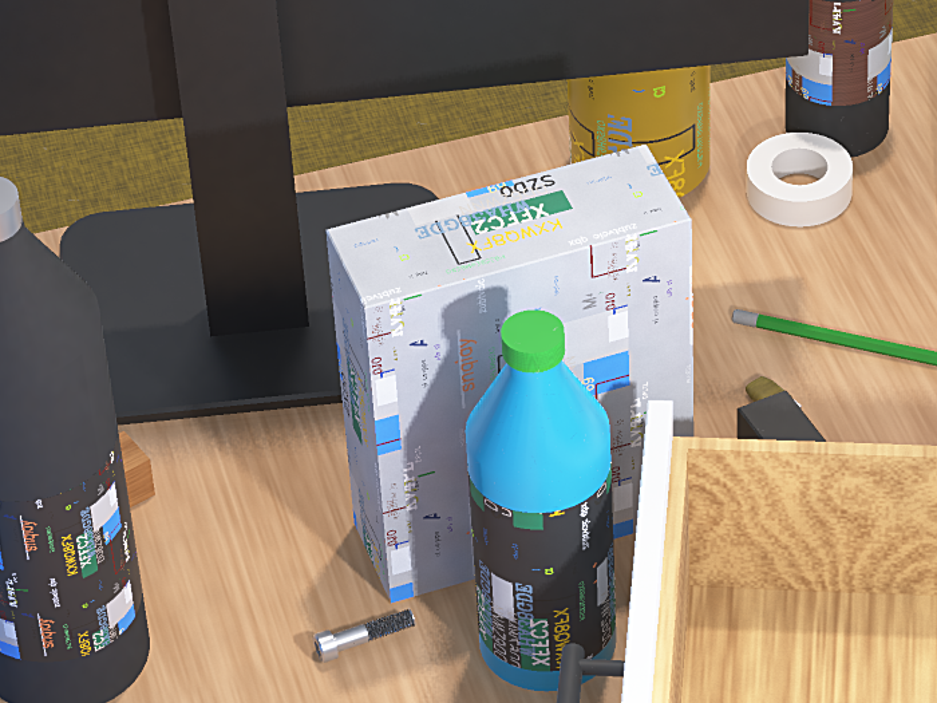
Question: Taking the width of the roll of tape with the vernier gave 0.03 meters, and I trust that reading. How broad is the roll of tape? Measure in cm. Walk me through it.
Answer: Actual size ≈ 3.0 cm (from the question)
So the width is 3.0 cm.
